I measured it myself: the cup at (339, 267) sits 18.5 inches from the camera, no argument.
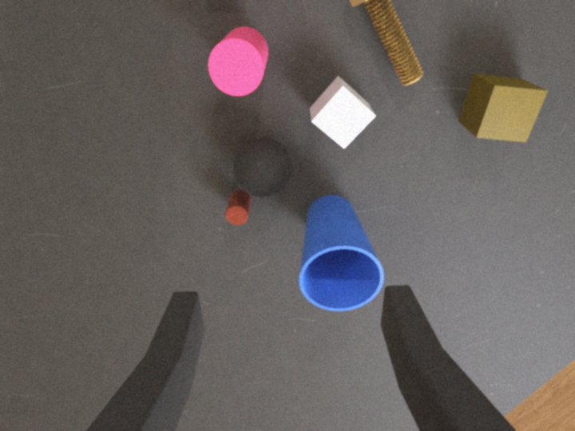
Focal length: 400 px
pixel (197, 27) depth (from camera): 15.6 inches
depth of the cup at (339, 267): 18.5 inches
